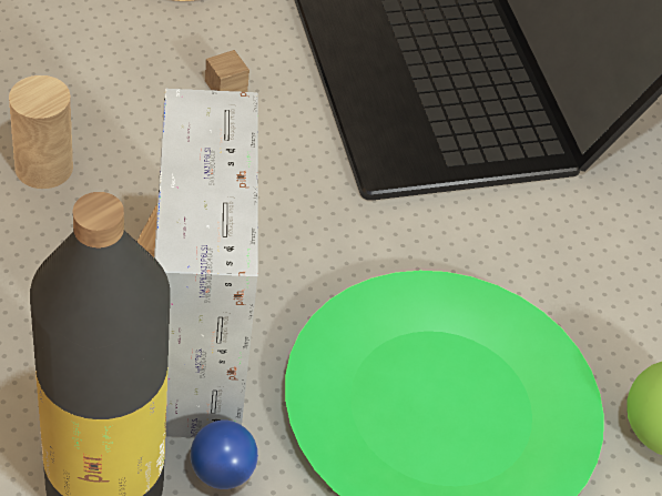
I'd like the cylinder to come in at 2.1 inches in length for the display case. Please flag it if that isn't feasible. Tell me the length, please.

4 inches

